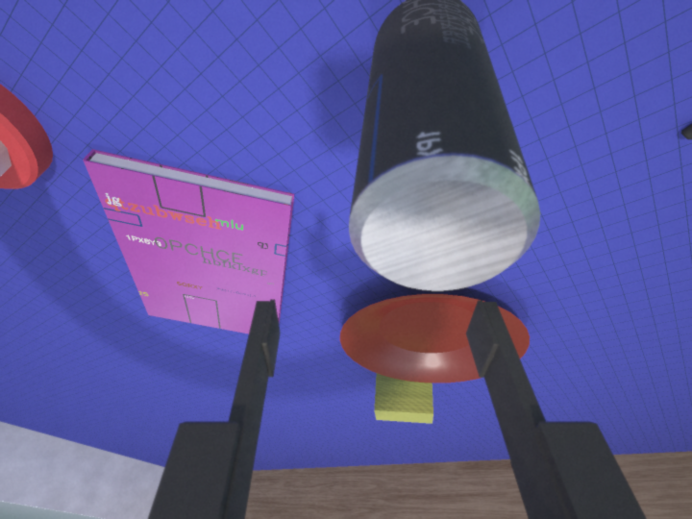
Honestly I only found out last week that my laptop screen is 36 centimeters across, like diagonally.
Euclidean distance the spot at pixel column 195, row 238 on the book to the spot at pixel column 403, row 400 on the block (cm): 31
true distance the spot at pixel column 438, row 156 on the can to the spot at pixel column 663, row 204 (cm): 25
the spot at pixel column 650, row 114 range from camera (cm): 20
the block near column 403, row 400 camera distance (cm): 46
